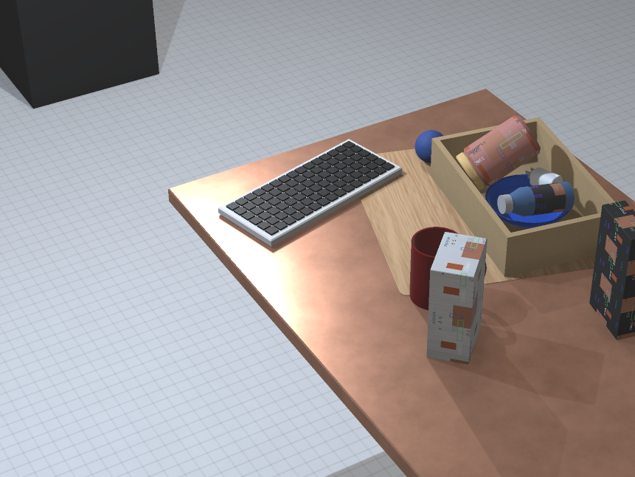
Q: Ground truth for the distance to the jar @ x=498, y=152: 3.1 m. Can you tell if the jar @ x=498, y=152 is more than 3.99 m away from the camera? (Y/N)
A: N
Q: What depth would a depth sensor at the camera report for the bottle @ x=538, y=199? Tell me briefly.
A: Depth: 3.02 m.
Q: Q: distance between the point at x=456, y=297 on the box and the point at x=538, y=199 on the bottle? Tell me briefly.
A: 0.46 m
